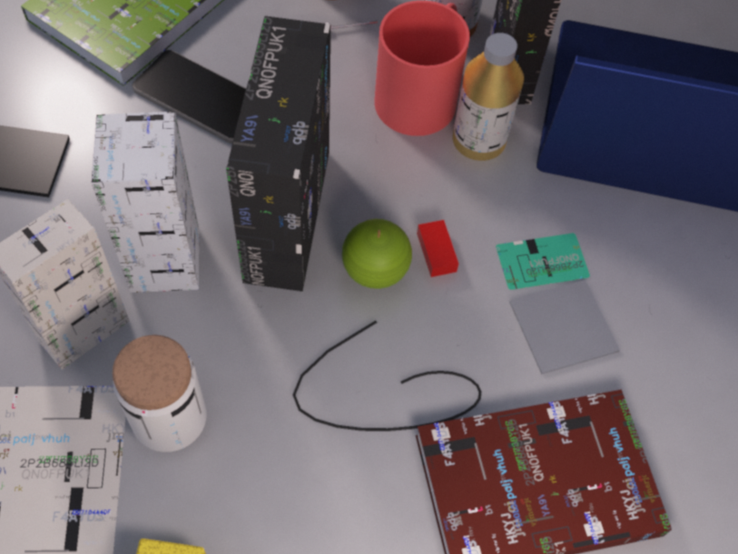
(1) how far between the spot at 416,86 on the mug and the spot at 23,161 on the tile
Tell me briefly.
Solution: approx 0.421 m
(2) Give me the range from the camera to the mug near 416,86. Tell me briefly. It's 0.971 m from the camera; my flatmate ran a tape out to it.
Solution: That's given as 0.971 m.
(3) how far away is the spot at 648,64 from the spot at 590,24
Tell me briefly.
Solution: It comes to 0.082 m.
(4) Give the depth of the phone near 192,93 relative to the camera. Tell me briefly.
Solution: 1.044 m.
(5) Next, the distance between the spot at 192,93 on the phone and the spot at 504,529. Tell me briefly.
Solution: Straight line: 0.559 m.
